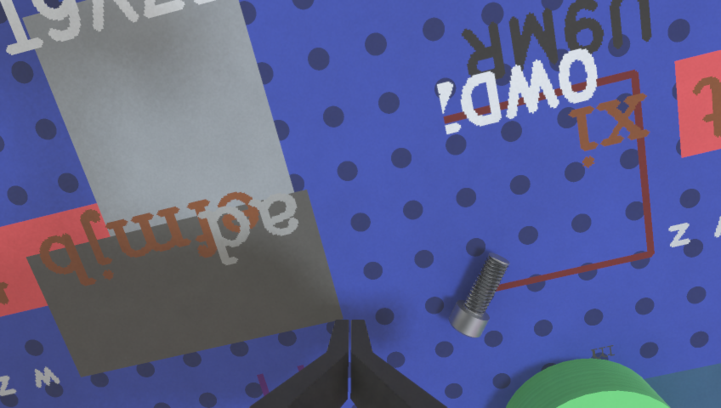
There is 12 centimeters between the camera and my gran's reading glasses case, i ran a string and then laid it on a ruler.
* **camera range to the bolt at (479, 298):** 16.1 centimeters
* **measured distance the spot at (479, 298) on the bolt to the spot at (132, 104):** 13.2 centimeters
